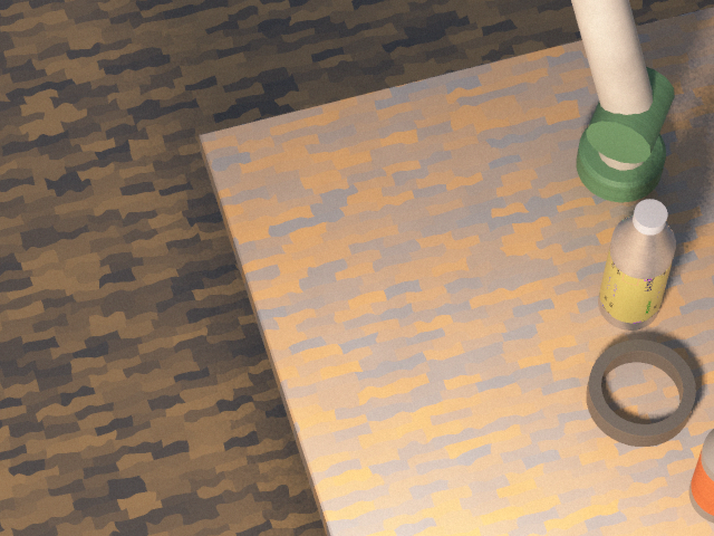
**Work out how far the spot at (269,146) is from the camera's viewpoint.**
Approximately 8.5 ft.

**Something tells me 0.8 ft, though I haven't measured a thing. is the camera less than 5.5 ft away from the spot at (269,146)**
no

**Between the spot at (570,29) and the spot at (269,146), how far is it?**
approx 3.1 ft

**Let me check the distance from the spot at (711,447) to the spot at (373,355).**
1.1 ft or so.

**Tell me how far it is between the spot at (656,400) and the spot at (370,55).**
My estimate is 3.4 ft.

